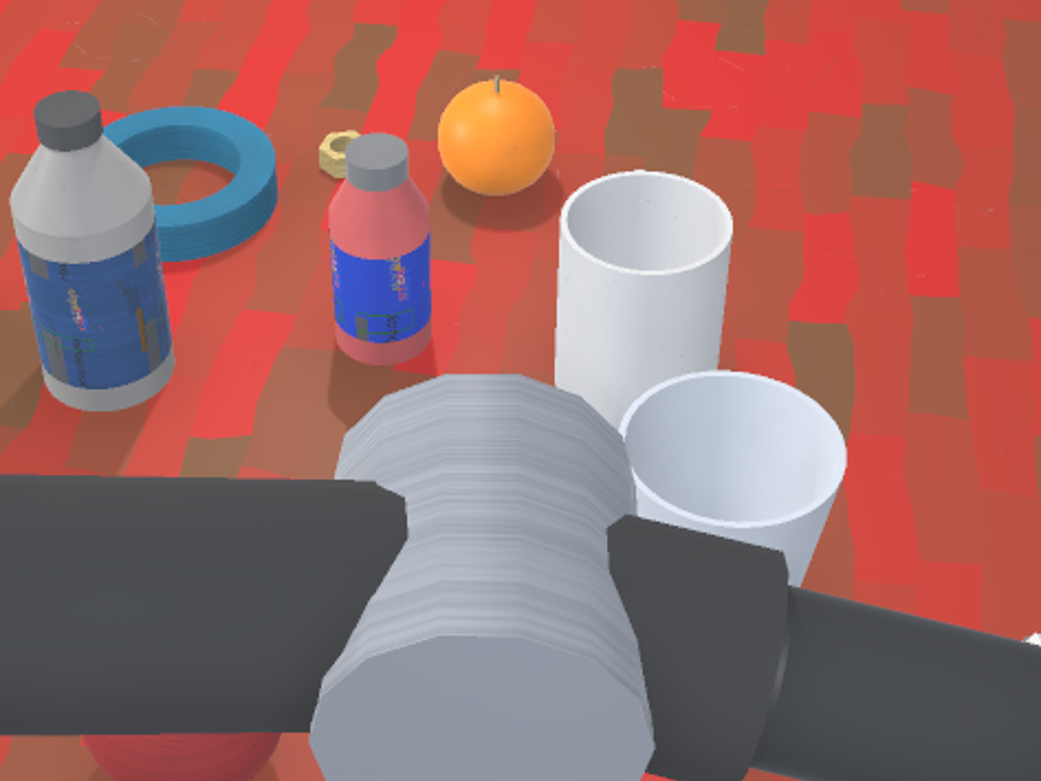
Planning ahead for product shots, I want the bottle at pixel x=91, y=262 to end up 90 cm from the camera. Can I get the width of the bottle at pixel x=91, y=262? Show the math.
Depth ≈ 91.0 cm
Edge pixels: (22, 261), (156, 239)
Apparent size = √((156 - 22)² + (261 - 239)²) = 136 px
Focal length ≈ 1940 px
Physical size = depth · apparent size / focal length = 91.0 · 136 / 1940 = 6.4 cm
